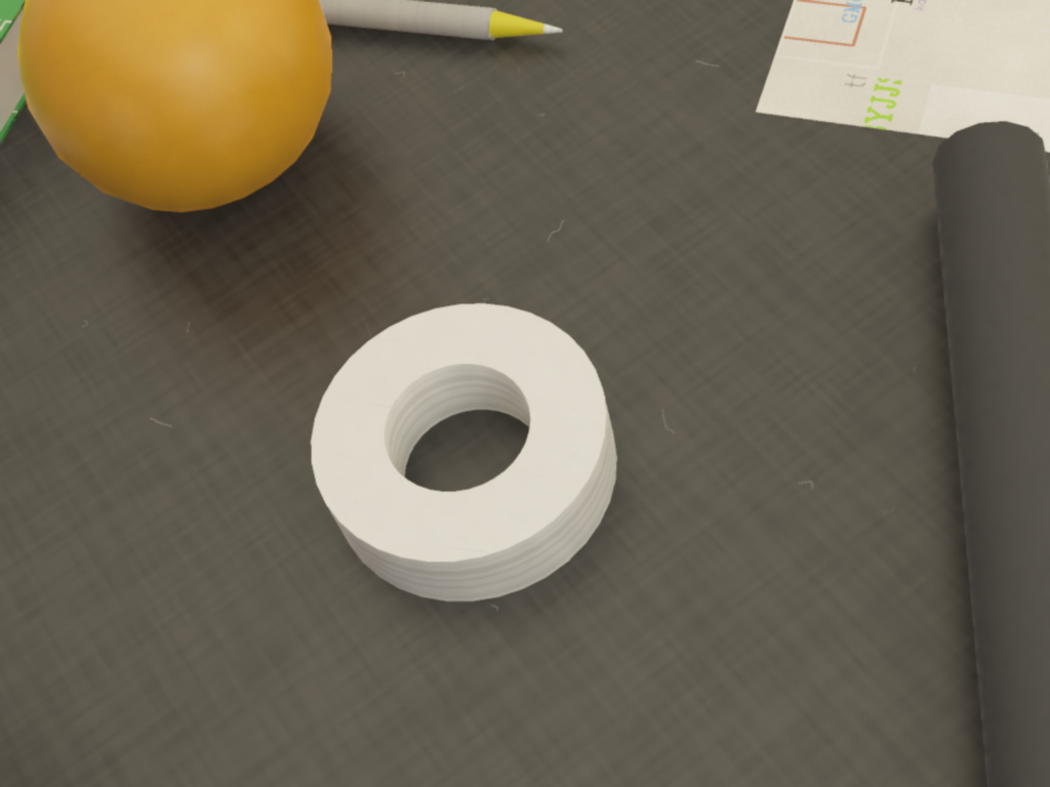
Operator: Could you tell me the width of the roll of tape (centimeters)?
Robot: 6.2
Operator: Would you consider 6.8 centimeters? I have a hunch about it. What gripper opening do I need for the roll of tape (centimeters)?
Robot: 6.2
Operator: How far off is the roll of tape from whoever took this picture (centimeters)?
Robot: 31.8
